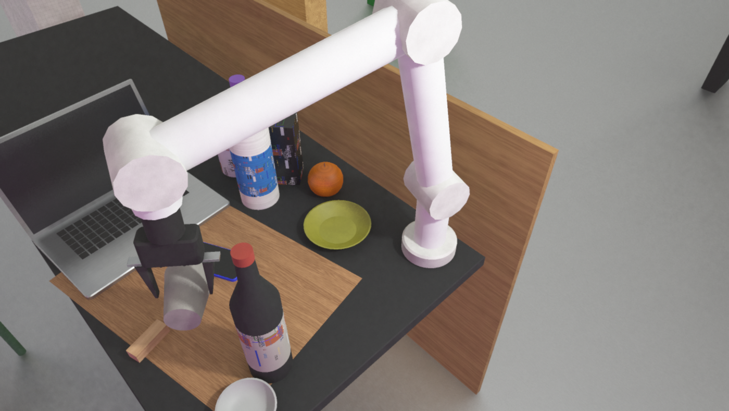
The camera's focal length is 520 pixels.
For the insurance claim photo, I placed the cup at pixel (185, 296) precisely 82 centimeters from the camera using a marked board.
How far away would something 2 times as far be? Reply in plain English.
Going by the figure you gave, it's 164 centimeters.
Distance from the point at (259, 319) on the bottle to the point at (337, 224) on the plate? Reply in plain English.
I get 42.5 centimeters.
